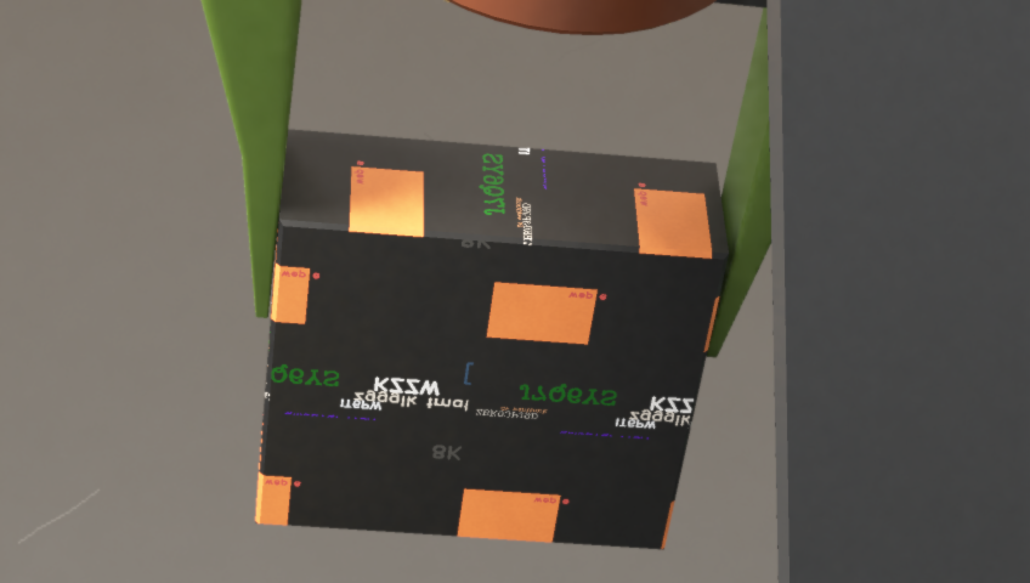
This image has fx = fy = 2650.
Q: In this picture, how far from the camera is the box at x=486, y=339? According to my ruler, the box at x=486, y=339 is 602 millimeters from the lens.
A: You said it's 602 millimeters.
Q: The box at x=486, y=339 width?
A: 100 millimeters wide.
